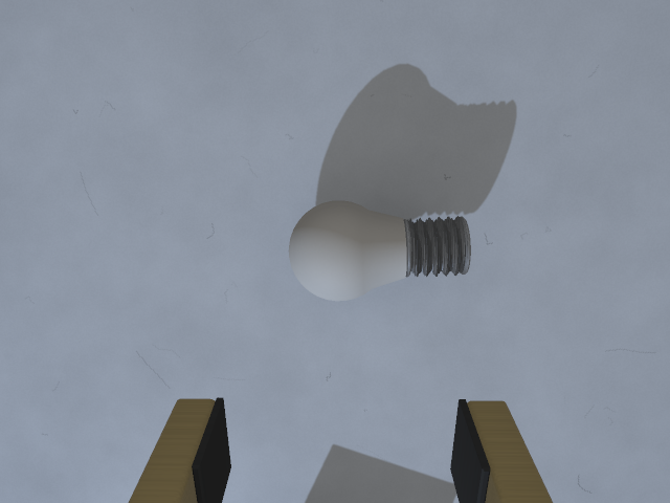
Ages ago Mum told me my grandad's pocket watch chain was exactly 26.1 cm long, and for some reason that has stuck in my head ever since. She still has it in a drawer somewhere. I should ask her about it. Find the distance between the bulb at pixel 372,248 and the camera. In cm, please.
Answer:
Approx. 18.9 cm
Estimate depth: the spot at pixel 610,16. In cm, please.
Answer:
Approx. 20.6 cm
